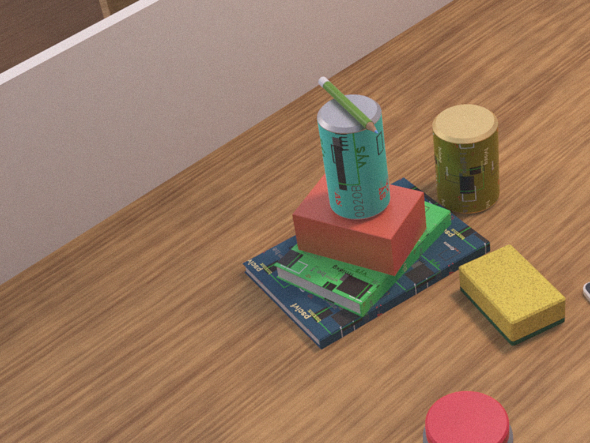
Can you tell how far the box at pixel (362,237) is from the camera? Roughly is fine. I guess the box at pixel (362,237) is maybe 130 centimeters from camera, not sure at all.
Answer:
around 117 centimeters
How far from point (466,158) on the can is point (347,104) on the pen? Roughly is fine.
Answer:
around 19 centimeters
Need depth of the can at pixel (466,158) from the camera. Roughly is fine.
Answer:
around 124 centimeters
